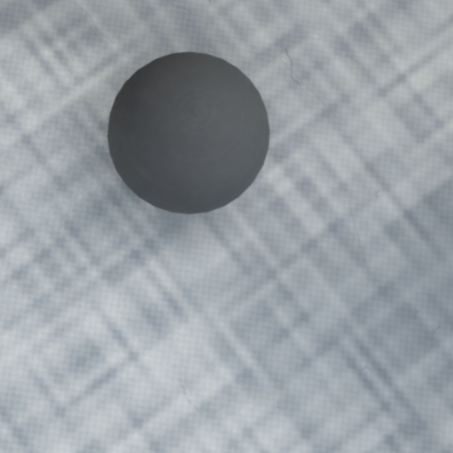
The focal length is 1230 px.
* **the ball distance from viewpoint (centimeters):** 30.3
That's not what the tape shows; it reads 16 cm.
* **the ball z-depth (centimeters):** 16
